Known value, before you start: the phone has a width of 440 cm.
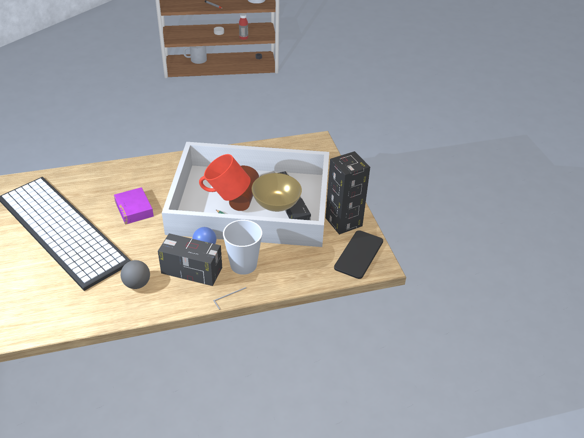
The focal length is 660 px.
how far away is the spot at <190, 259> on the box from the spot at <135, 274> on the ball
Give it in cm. 13 cm
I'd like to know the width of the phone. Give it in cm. I think there's been a mix-up: it looks like 7 cm, not 440 cm.
